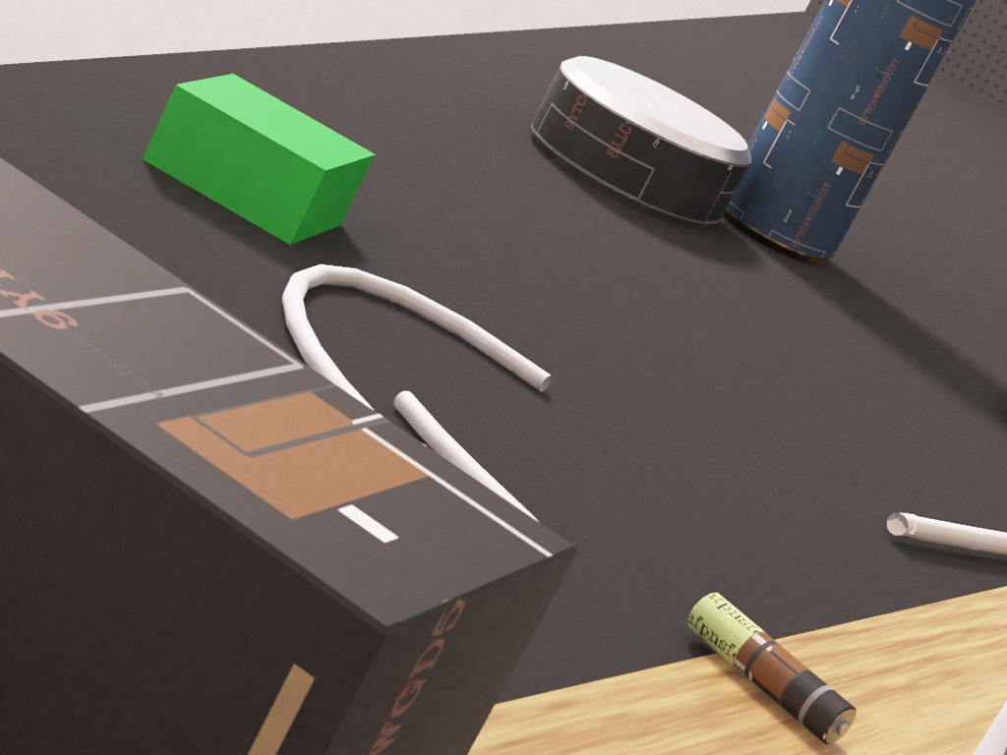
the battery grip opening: 10 mm
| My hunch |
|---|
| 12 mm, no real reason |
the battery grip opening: 10 mm
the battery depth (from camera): 526 mm
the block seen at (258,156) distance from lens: 667 mm
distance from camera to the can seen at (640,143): 895 mm
